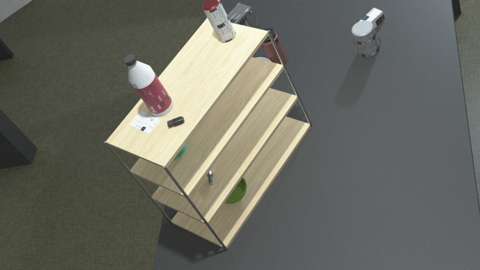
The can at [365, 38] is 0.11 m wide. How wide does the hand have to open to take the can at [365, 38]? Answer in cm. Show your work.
Actual span = 11.0 cm, as given
So the width is 11.0 cm.
